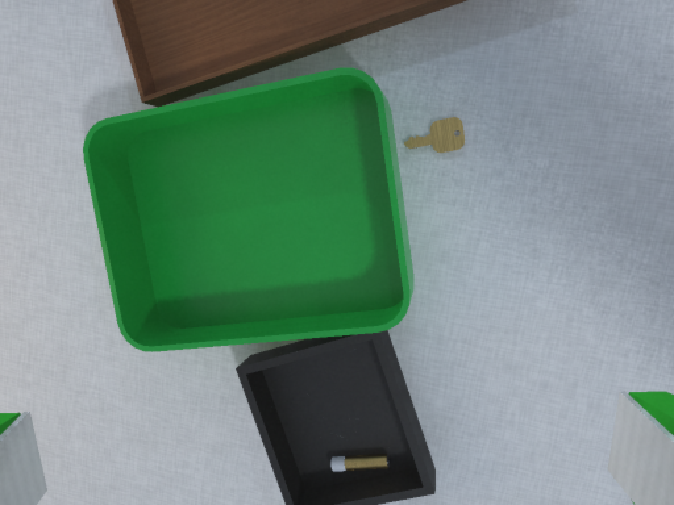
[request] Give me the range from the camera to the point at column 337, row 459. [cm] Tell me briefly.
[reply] Around 37.5 centimeters.
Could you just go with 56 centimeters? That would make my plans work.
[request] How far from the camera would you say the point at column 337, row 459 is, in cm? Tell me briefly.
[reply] Somewhere near 37.5 centimeters.
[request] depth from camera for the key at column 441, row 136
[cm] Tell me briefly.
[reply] That's 33.3 centimeters.
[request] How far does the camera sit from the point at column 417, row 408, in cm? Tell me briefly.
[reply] 36.7 centimeters from the camera.
